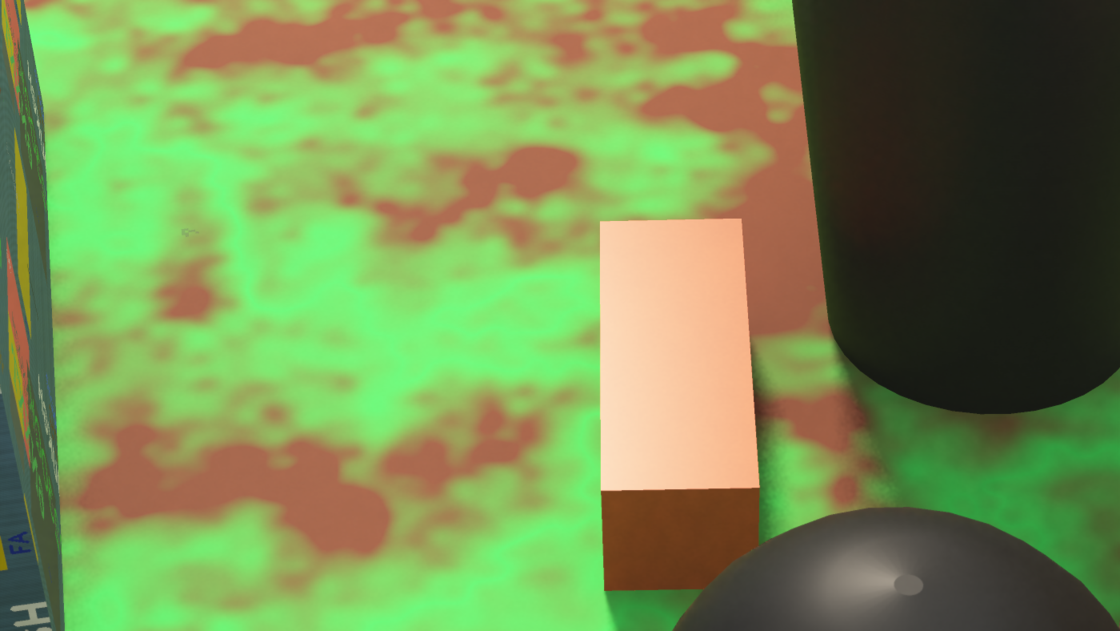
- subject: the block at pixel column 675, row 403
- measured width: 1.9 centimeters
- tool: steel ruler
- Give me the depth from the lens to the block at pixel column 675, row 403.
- ~34.8 centimeters
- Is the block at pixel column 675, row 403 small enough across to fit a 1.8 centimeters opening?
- no
